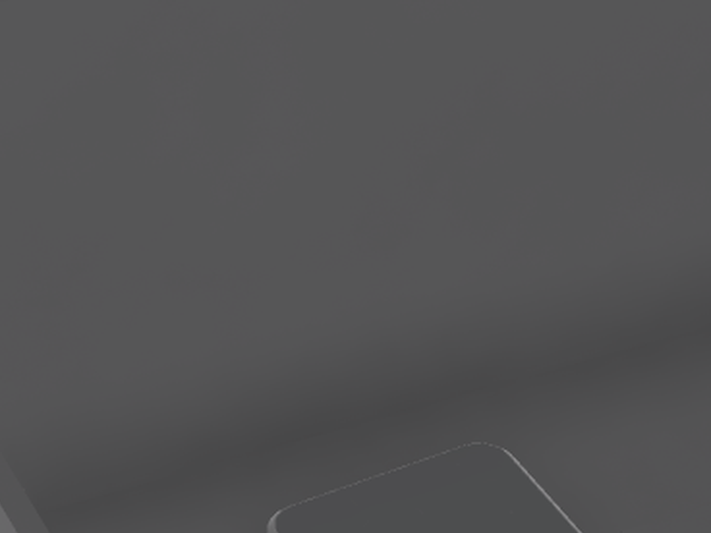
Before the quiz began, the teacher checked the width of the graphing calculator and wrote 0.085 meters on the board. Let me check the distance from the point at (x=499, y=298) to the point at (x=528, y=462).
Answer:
0.05 meters.
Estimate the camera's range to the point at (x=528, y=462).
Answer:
1.38 meters.
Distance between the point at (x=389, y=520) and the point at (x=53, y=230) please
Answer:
0.12 meters.
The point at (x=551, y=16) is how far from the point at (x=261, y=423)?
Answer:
0.14 meters.
